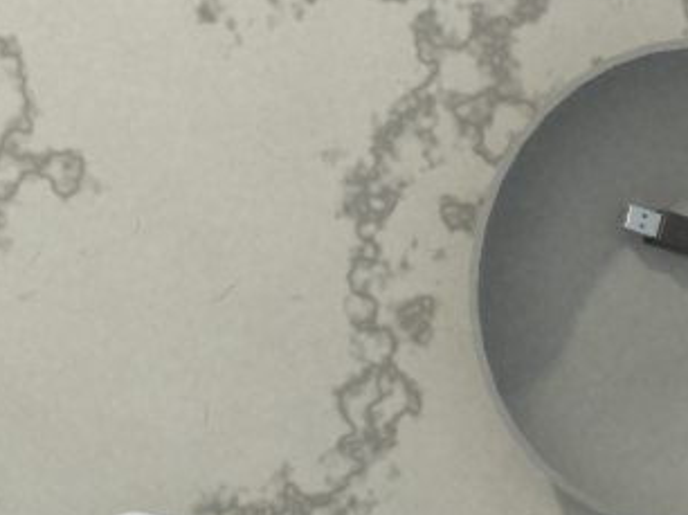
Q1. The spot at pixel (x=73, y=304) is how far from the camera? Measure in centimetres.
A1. 33.8 cm

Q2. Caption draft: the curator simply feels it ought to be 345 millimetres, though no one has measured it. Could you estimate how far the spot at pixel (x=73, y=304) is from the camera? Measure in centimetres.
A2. 33.8 cm

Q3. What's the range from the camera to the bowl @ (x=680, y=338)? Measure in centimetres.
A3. 38.1 cm

